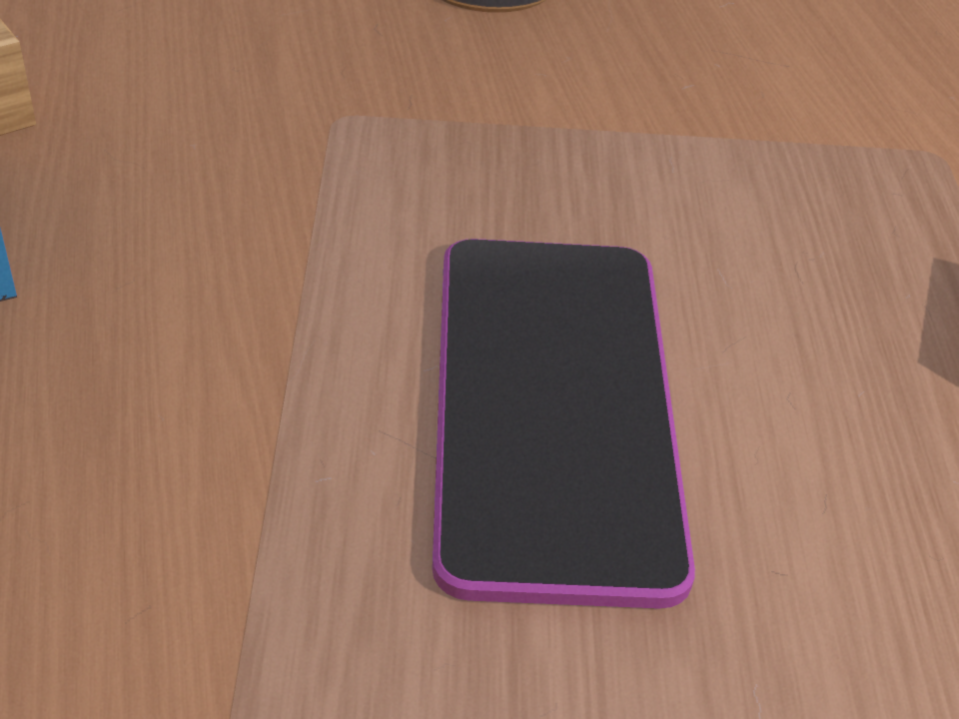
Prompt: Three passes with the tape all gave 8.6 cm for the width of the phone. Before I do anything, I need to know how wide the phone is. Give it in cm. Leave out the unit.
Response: 8.6

